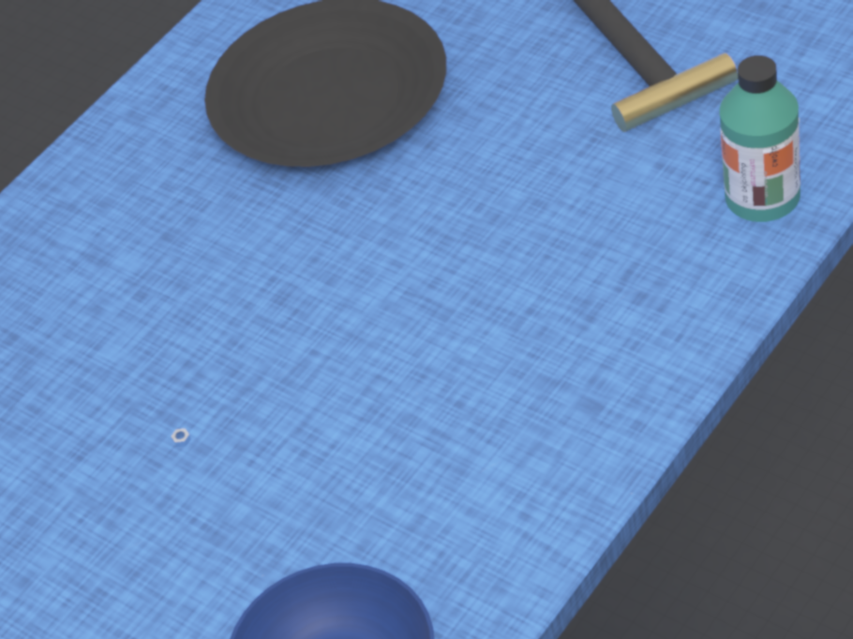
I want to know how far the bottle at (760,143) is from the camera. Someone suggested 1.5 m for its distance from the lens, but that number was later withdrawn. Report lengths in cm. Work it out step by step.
Actual size ≈ 6.1 cm
Edge pixels: (721, 139), (799, 137)
Size in pixels = √((799 − 721)² + (139 − 137)²) = 78 px
Focal length ≈ 2060 px
Distance = focal length × actual size ÷ size in pixels = 2060 × 6.1 ÷ 78 = 161.1 cm
